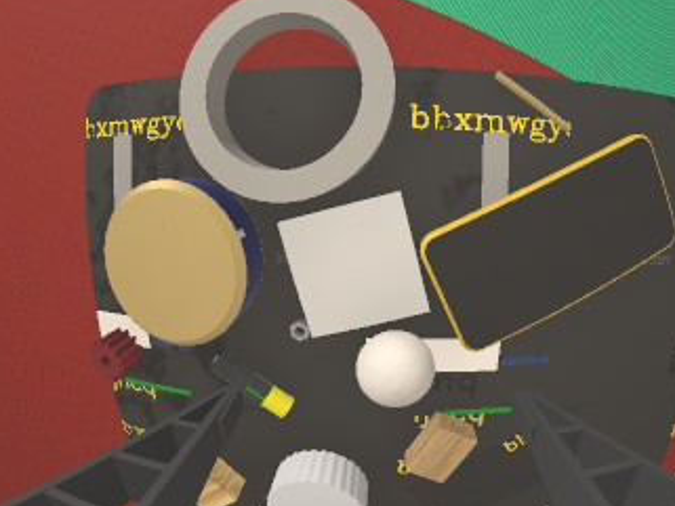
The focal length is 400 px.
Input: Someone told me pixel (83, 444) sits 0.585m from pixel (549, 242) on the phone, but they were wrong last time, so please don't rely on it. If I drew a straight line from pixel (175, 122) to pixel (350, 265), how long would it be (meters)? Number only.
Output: 0.125
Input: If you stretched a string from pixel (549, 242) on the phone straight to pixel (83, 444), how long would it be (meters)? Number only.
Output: 0.383
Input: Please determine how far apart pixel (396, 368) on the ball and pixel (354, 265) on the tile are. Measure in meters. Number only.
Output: 0.057
